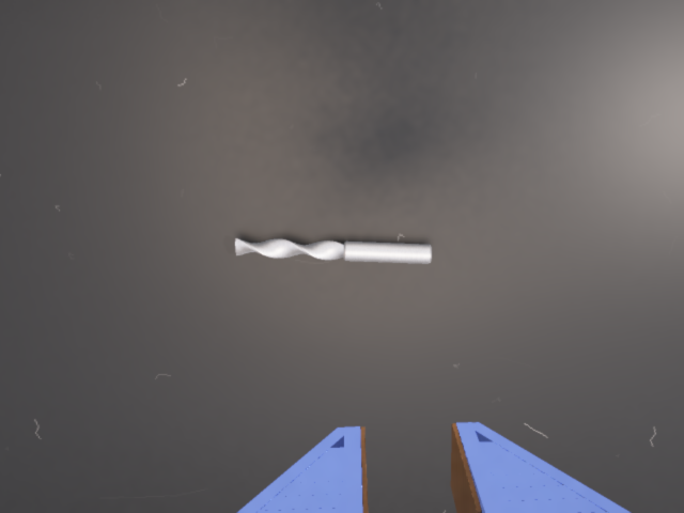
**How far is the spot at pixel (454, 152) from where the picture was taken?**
0.324 meters.

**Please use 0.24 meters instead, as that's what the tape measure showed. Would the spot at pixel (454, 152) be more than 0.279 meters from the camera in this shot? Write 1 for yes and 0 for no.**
0

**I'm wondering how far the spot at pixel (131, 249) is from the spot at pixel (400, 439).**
0.15 meters.

